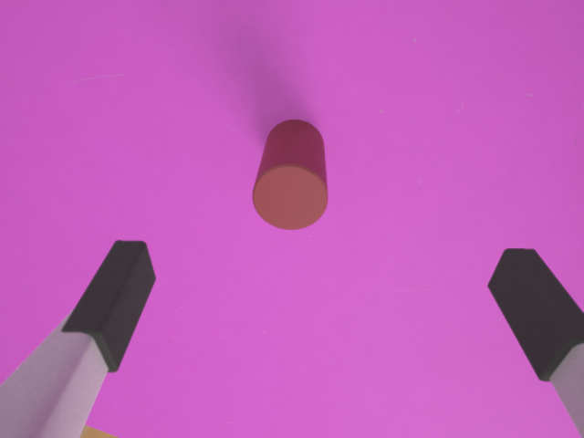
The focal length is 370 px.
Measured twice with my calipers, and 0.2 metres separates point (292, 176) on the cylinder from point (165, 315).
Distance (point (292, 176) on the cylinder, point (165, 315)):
0.2 metres
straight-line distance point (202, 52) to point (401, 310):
0.23 metres
